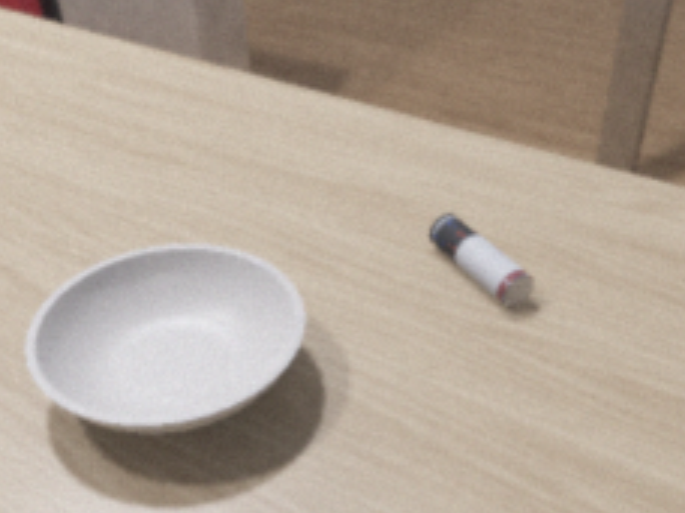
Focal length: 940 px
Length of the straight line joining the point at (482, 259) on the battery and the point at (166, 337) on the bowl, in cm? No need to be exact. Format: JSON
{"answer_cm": 12}
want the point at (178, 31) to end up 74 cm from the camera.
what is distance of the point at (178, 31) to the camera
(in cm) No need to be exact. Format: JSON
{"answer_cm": 178}
